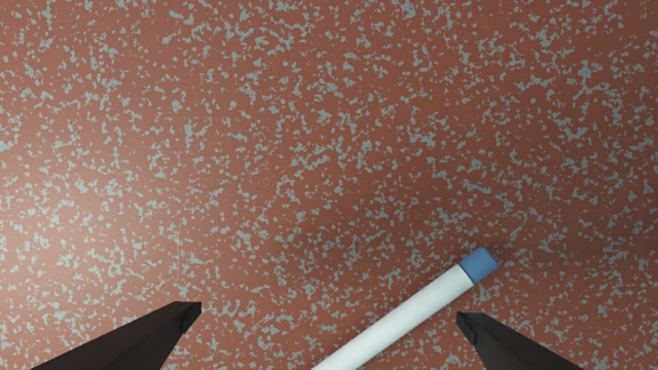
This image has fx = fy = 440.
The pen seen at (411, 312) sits 16.8cm from the camera.
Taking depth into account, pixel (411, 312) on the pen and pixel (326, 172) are 6.3cm apart.
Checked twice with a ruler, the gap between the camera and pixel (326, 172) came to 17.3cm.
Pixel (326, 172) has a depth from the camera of 17.3cm.
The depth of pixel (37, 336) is 18.3cm.
